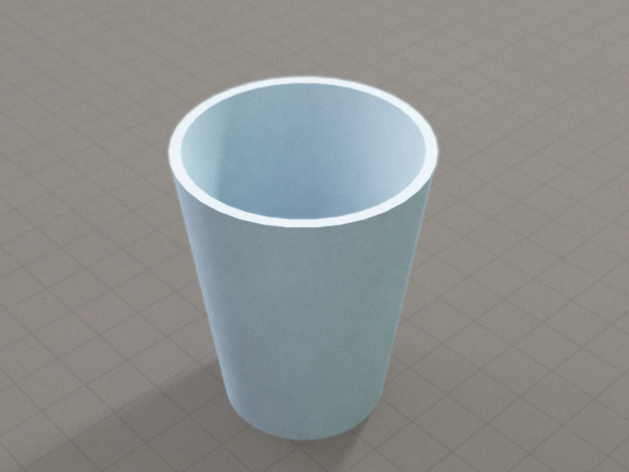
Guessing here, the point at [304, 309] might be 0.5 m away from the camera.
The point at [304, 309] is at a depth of 0.291 m.
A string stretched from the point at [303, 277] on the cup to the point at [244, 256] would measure 0.016 m.
